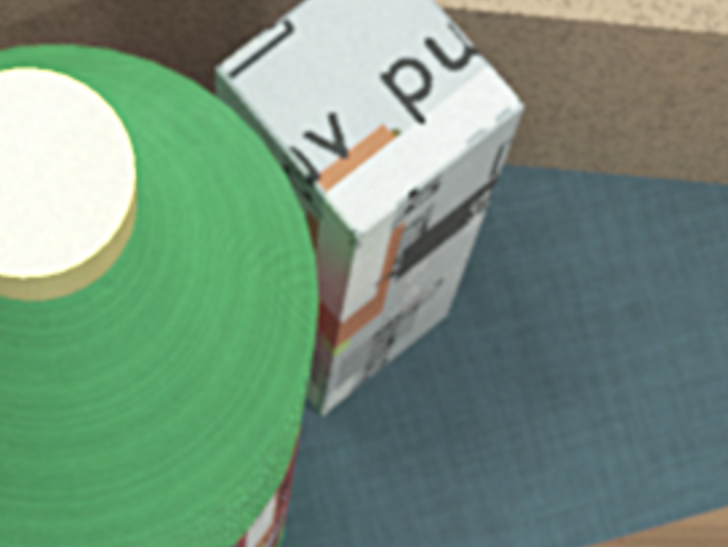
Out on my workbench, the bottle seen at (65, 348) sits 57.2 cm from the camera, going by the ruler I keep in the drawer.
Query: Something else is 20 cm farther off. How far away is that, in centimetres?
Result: 77.2 cm.
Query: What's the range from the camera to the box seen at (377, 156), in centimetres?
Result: Roughly 71 cm.
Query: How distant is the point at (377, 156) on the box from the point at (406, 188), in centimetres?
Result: Roughly 1.1 cm.
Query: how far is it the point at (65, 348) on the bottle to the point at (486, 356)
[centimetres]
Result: Roughly 39.4 cm.
